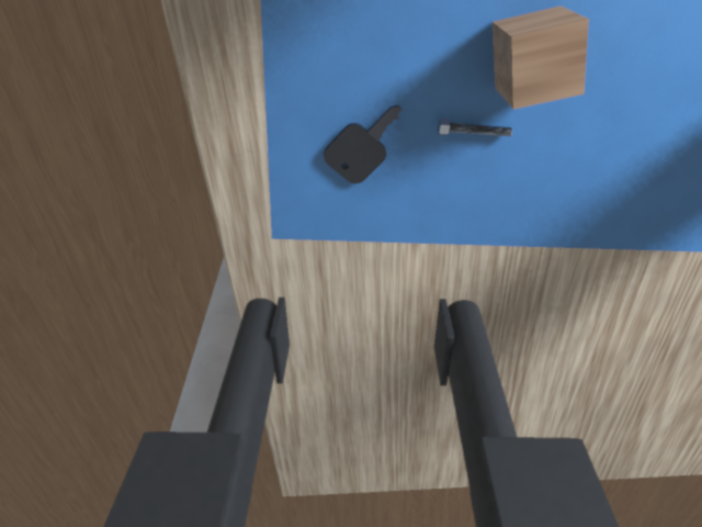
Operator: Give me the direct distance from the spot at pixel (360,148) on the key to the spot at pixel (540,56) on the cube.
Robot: about 0.095 m
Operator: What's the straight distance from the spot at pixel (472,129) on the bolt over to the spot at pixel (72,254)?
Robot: about 1.434 m
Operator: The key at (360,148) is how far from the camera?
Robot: about 0.261 m
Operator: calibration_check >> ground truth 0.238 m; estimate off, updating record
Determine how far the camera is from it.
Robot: 0.238 m
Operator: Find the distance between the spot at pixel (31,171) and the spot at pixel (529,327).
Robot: about 1.214 m
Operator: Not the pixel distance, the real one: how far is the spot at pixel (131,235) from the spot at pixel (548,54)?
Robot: about 1.236 m
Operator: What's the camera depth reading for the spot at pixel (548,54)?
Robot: about 0.191 m
